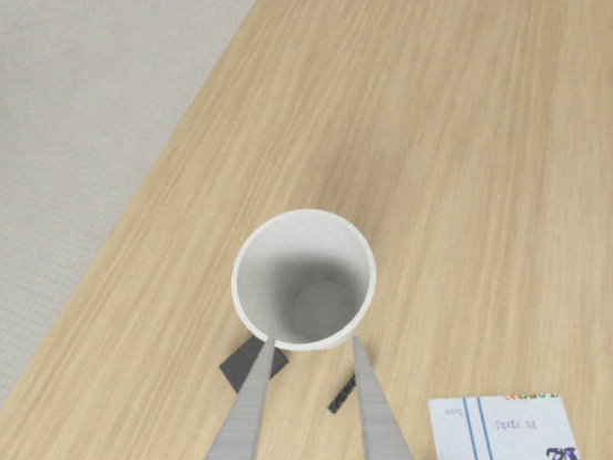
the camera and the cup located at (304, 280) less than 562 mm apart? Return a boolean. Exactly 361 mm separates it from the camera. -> True
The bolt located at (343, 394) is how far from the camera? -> 314 mm
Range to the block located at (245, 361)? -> 337 mm
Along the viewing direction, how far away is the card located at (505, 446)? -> 287 mm
